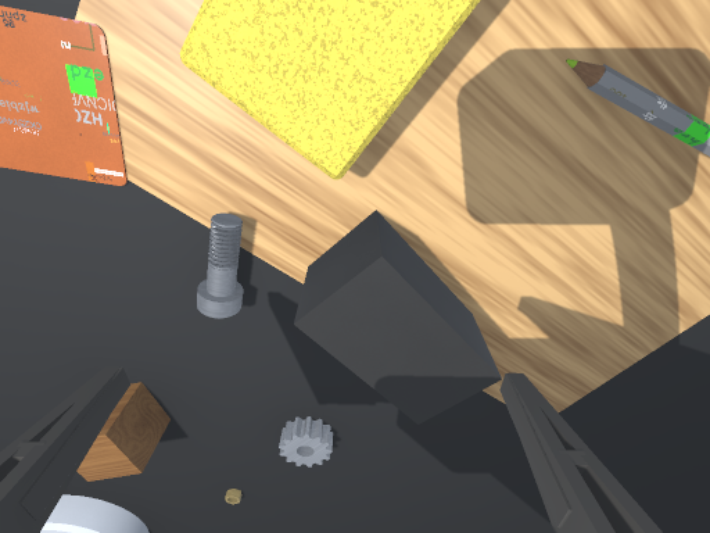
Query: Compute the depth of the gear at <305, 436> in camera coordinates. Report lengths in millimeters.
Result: Approximately 200 millimetres
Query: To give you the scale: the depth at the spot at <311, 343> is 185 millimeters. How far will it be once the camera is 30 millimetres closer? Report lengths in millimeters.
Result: 155 millimetres
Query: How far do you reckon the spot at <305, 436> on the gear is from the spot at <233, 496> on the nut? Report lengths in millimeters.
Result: Approximately 95 millimetres
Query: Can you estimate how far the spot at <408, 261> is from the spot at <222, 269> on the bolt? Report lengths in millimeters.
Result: Approximately 75 millimetres
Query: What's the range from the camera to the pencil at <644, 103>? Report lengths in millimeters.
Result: Approximately 120 millimetres
